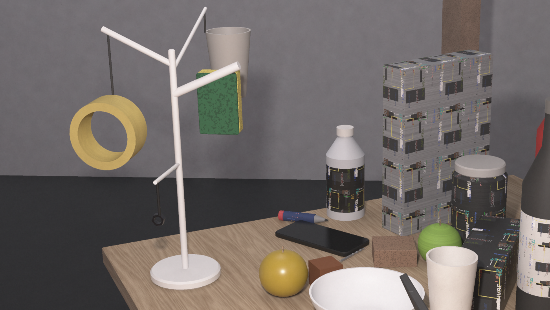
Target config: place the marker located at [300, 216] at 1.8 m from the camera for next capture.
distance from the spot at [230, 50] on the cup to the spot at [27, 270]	2.15 m.
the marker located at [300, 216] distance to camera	1.592 m.
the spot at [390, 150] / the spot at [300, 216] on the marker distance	0.204 m.
